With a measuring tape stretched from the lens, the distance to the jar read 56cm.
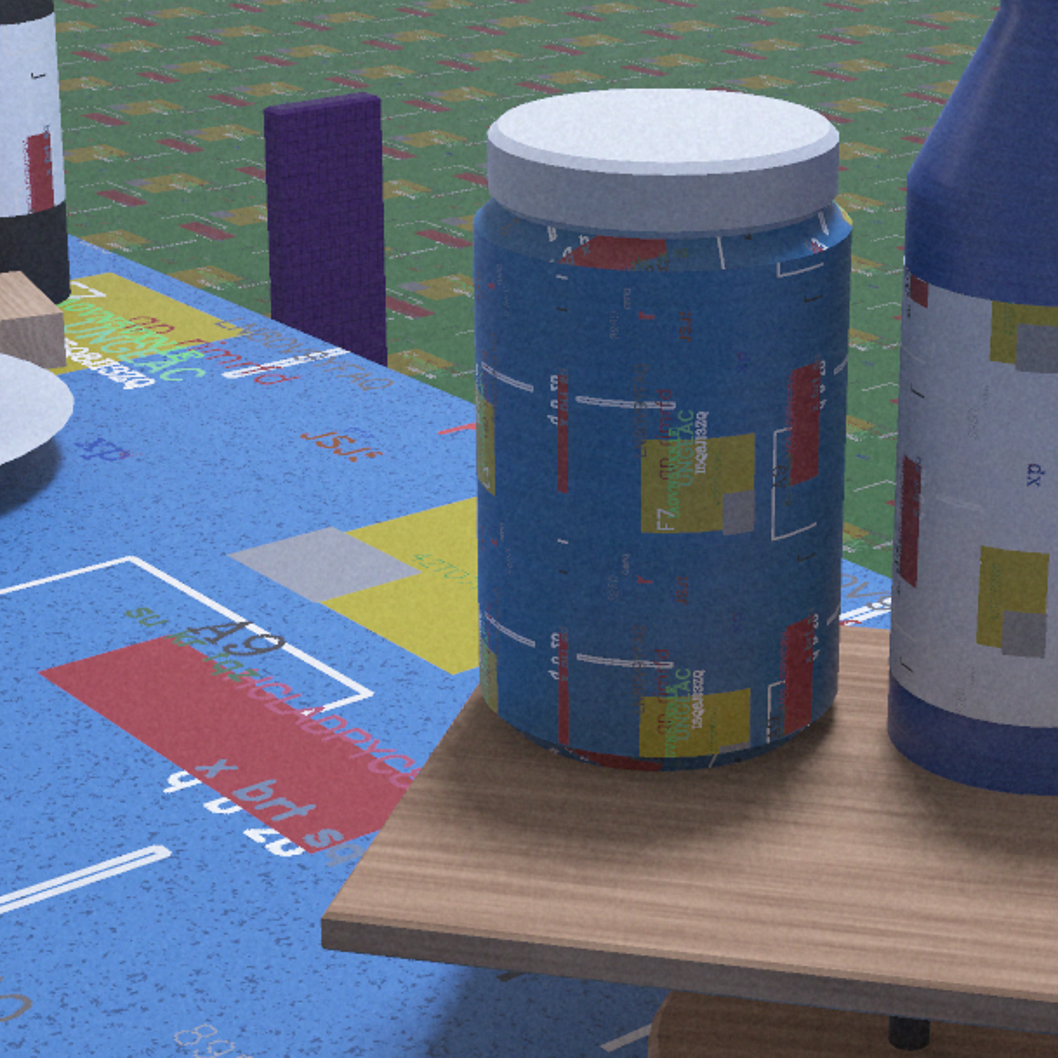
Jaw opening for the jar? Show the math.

Distance from the camera = 56.0 cm (from the question)
Edge pixels: (476, 429), (845, 429)
Apparent size = 845 - 476 = 369 px
Focal length ~ 2780 px
Actual size = distance from the camera * apparent size / focal length = 56.0 * 369 / 2780 = 7.4 cm
